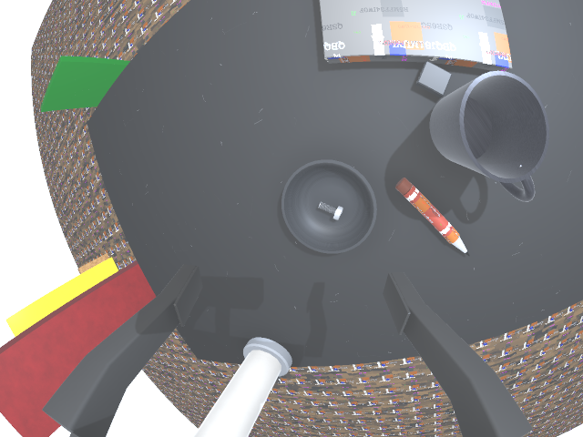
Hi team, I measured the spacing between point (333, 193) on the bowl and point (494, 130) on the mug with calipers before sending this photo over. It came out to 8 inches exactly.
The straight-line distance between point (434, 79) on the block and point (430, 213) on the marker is 6 inches.
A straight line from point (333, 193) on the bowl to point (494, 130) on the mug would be 8 inches long.
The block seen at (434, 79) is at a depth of 8 inches.
